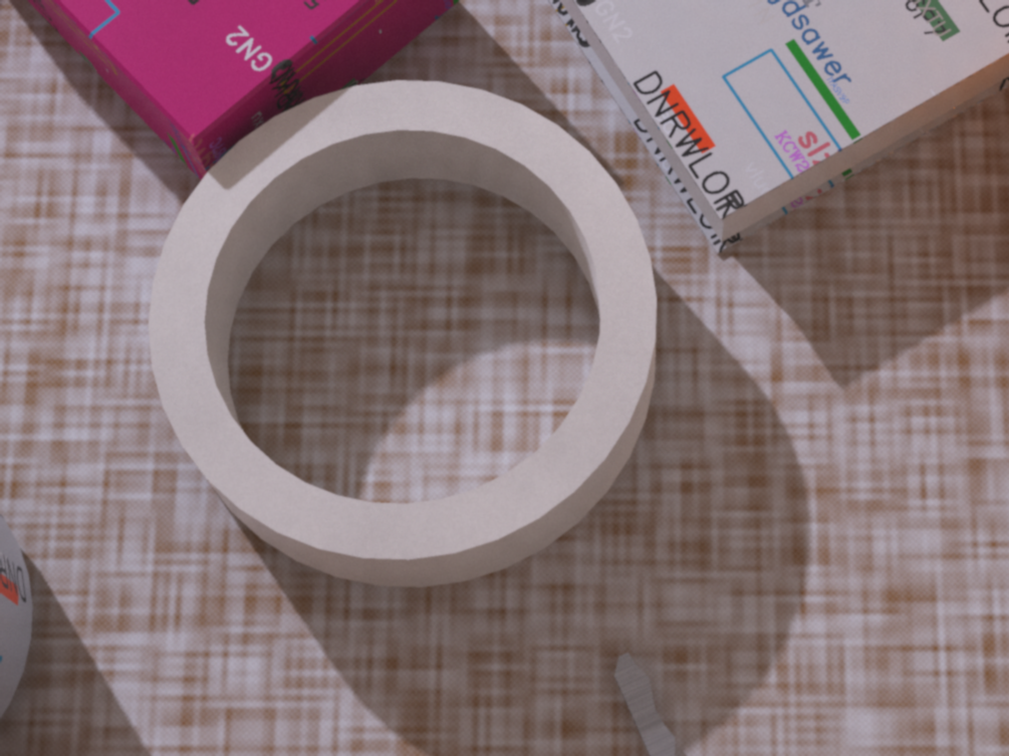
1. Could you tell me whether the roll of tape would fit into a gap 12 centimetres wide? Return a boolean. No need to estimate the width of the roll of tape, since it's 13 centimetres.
false
